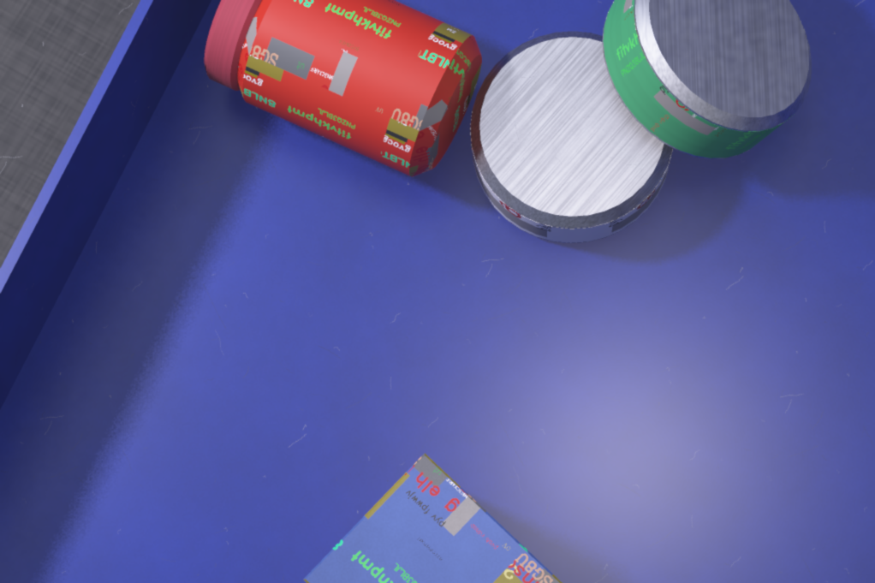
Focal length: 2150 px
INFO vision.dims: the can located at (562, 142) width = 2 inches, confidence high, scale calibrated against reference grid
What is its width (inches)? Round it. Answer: 2 inches.
